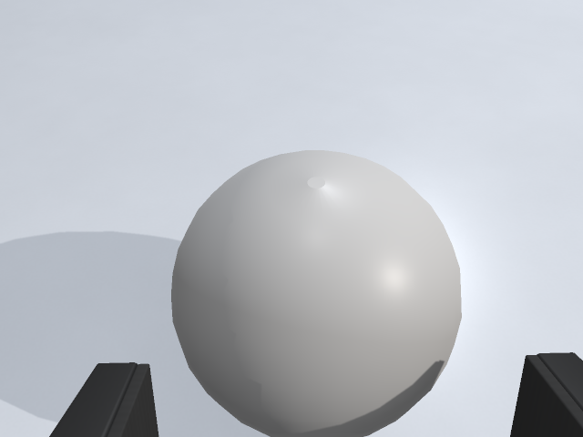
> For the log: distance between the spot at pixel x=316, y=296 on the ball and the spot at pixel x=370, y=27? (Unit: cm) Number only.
26.4
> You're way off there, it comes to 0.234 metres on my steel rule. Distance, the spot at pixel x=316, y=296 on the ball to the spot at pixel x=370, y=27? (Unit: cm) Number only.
23.4
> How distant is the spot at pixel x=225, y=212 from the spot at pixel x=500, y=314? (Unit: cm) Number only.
8.8
